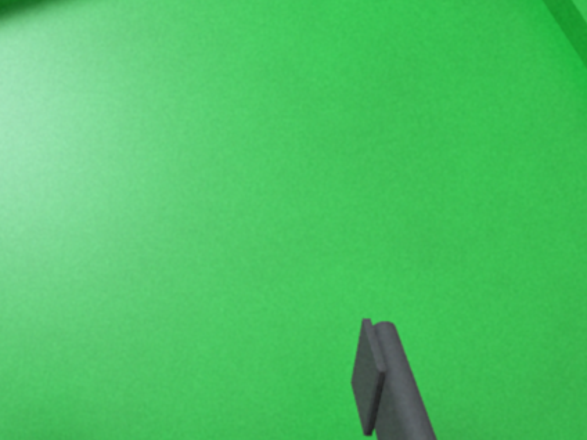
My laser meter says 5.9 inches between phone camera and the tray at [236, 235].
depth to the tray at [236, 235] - 5.9 inches
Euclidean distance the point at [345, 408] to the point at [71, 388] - 2.3 inches
